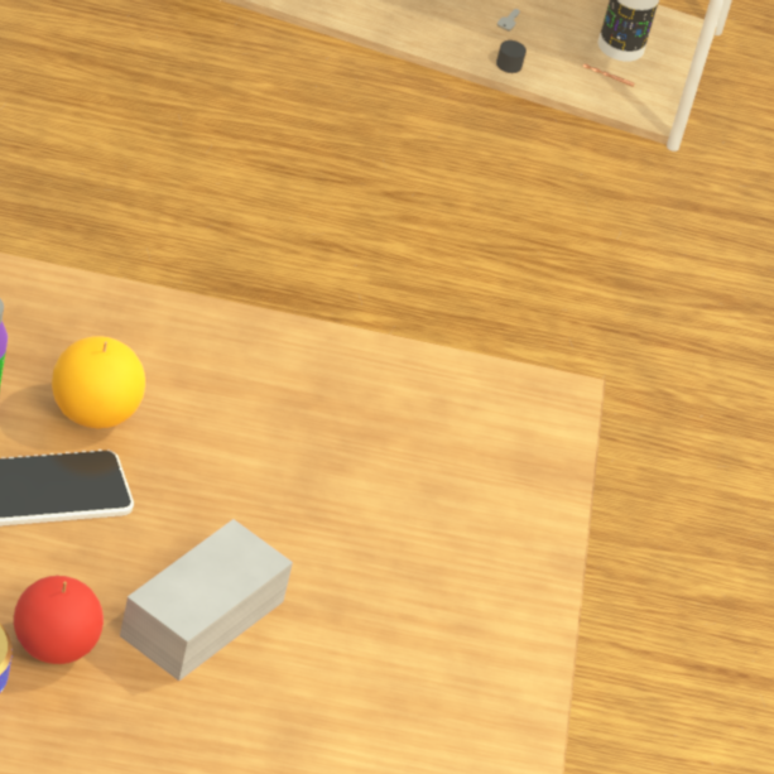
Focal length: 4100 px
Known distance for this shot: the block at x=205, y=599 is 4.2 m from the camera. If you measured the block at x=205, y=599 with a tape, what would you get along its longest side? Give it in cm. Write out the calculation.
Distance from the camera ≈ 420.0 cm (given)
Edge pixels: (139, 649), (272, 548)
Apparent span = √((272 - 139)² + (649 - 548)²) = 167 px
Actual span = distance from the camera · apparent span / focal length = 420.0 · 167 / 4100 = 17.1 cm
